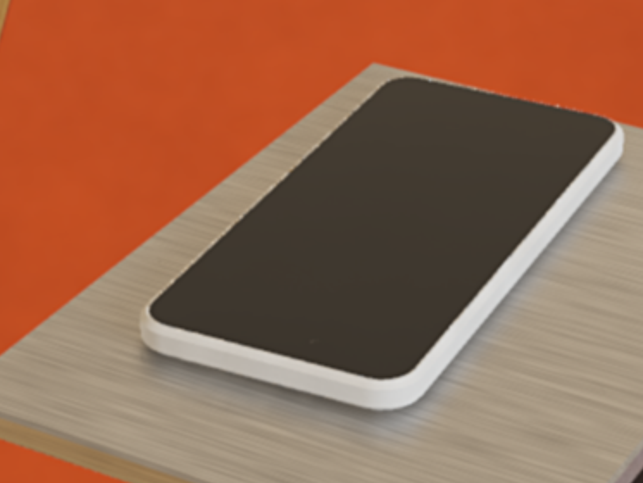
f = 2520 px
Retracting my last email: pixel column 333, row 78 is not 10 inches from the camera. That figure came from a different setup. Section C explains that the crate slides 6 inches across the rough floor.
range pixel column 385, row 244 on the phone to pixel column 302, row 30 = 27 inches
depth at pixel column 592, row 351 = 24 inches
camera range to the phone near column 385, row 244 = 25 inches
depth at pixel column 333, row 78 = 50 inches
